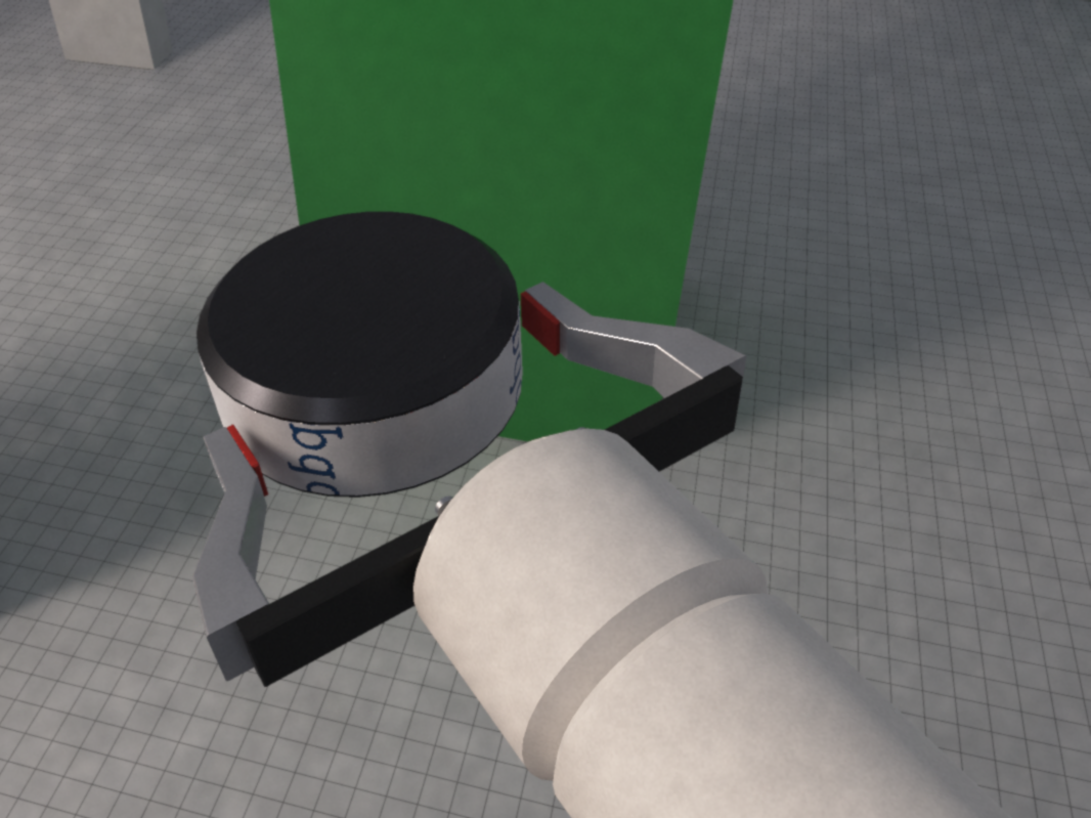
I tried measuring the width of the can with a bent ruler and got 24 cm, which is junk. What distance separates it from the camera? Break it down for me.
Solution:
True size: about 7.9 cm
Edge pixels: (205, 372), (520, 336)
Apparent size = sqrt((520 - 205)^2 + (372 - 336)^2) = 317 px
Focal length: about 1020 px
Distance = focal length * true size / apparent size = 1020 * 7.9 / 317 = 25.4 cm
